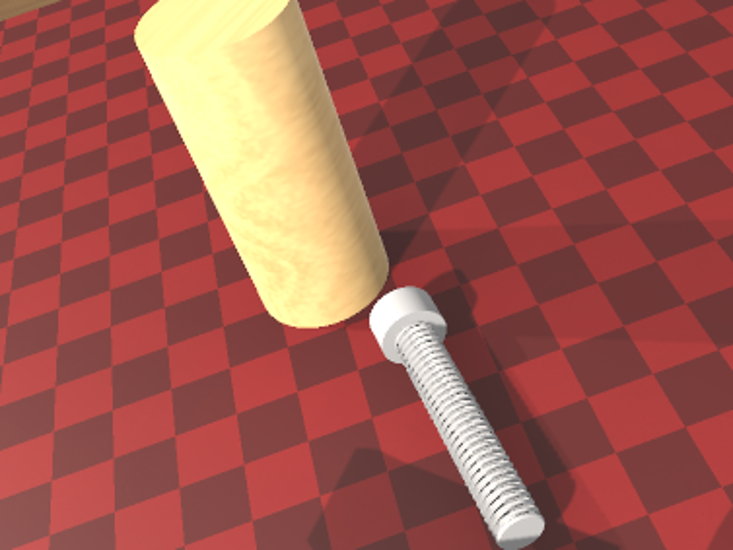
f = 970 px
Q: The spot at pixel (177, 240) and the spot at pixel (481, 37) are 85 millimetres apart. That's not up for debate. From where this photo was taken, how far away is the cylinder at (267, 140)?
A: Around 144 millimetres
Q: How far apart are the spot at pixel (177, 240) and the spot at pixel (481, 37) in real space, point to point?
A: 85 millimetres
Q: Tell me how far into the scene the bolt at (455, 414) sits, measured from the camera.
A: Around 139 millimetres
